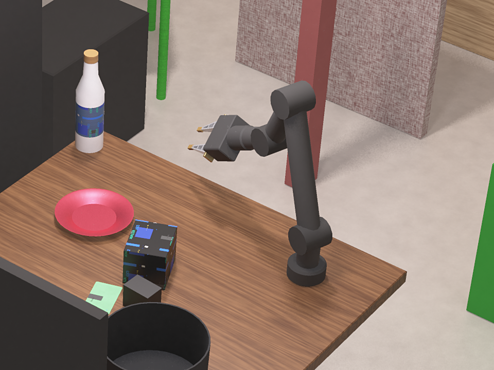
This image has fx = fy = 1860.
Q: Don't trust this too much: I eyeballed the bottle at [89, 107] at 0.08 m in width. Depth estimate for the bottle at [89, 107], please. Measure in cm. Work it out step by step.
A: Actual span ≈ 5.9 cm
Edge pixels: (75, 100), (104, 101)
Span in the image = √((104 - 75)² + (101 - 100)²) = 29 px
Distance from the camera = focal length × actual span / span in the image = 1860 × 5.9 / 29 = 378.4 cm
